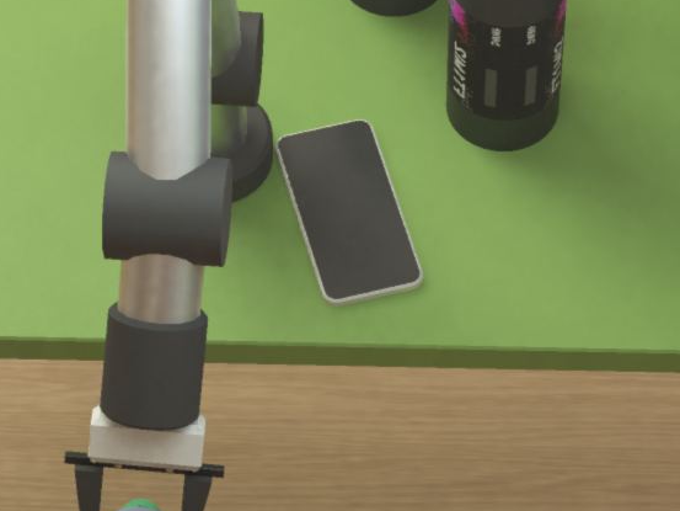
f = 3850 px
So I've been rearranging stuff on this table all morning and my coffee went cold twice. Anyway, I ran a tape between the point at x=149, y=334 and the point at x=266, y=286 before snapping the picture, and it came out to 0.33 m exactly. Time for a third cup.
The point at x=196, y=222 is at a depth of 2.05 m.
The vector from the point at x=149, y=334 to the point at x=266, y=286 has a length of 0.33 m.
